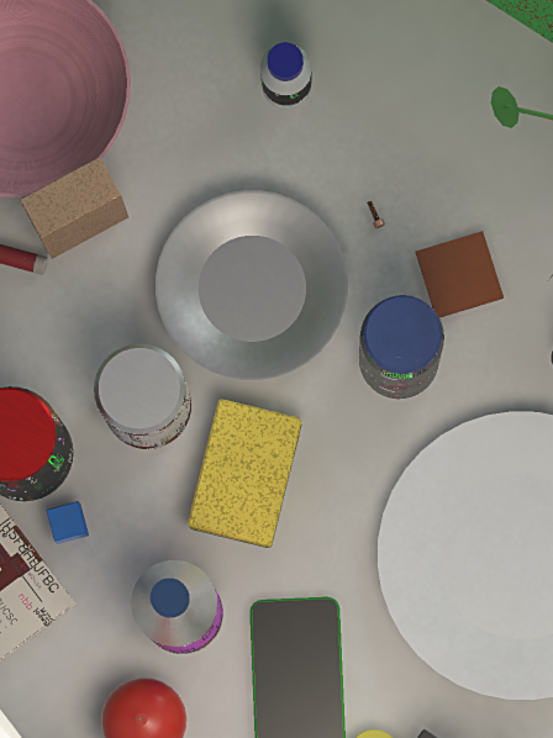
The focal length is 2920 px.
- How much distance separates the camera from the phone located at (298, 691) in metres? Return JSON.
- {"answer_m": 2.43}
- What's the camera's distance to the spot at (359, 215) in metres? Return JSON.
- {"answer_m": 2.5}
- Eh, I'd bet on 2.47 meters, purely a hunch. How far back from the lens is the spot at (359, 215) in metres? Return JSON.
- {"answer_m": 2.5}
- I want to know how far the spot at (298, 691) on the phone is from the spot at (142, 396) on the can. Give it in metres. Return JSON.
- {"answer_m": 0.28}
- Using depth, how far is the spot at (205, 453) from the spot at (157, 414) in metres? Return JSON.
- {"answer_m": 0.09}
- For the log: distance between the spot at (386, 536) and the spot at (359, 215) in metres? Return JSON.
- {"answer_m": 0.28}
